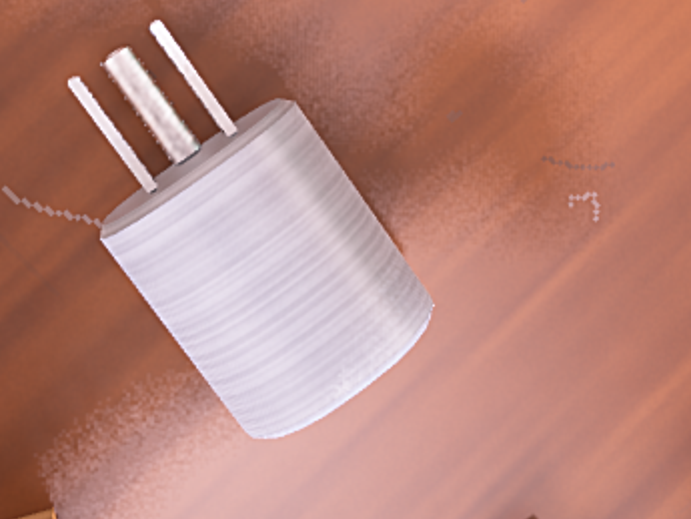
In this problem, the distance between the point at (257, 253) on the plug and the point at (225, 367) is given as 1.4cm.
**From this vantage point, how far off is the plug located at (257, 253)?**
14.3cm.

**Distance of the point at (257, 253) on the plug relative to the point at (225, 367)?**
1.4cm.

